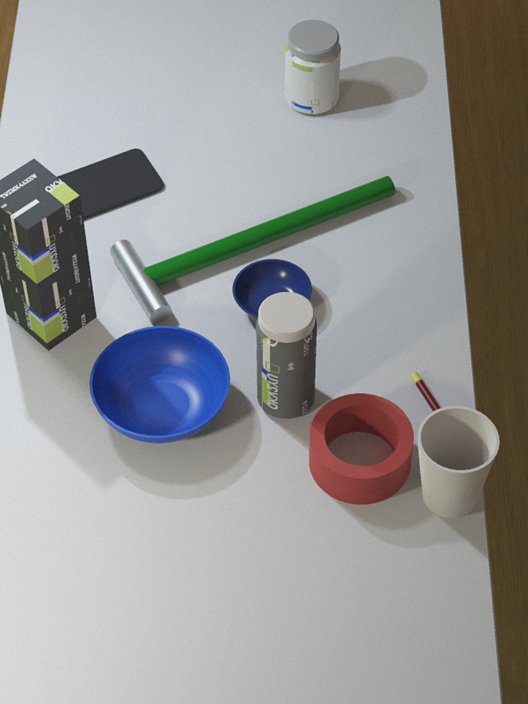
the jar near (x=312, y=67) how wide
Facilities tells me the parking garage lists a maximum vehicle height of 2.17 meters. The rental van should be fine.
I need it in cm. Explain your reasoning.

Distance ≈ 196.8 cm
Edges: (285, 67), (339, 67)
Apparent size = 339 − 285 = 54 px
Focal length ≈ 1630 px
Real size = distance × apparent size ÷ focal length = 196.8 × 54 ÷ 1630 = 6.5 cm
